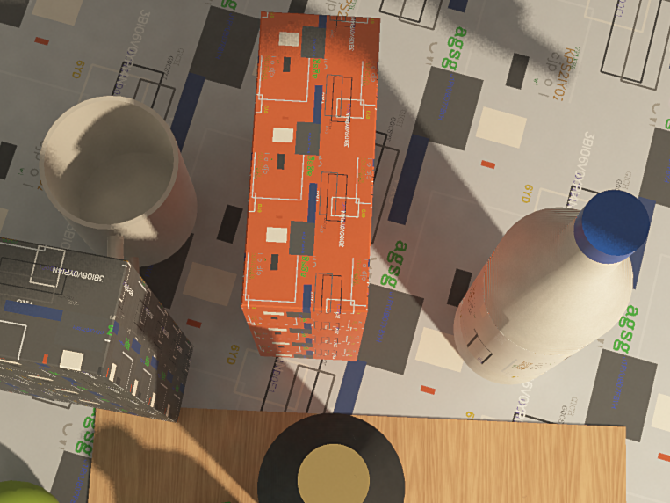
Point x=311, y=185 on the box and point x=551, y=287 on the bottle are 14 cm apart.
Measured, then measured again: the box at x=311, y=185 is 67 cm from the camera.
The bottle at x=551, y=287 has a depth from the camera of 63 cm.
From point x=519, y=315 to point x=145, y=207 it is 34 cm.
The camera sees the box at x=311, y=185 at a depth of 67 cm.
